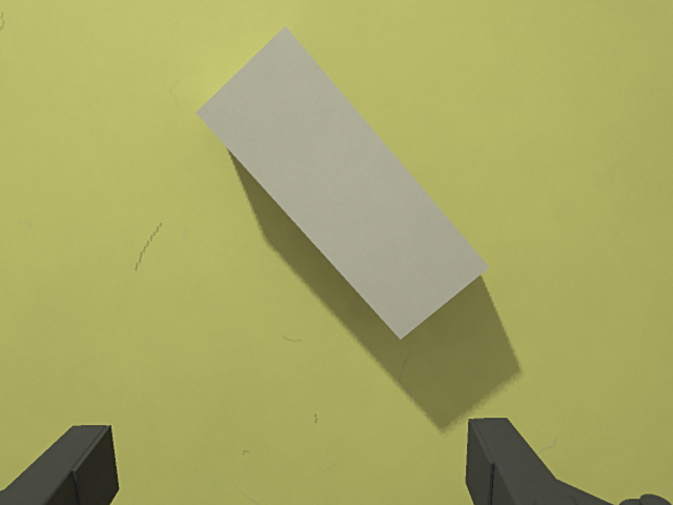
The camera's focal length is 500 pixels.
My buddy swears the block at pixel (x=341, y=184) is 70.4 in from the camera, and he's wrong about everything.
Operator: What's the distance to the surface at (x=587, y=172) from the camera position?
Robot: 5.4 in.
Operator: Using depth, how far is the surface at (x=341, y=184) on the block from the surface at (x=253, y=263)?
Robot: 1.5 in.
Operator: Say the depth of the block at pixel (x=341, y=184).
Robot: 4.8 in.
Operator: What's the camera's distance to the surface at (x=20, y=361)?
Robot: 5.9 in.
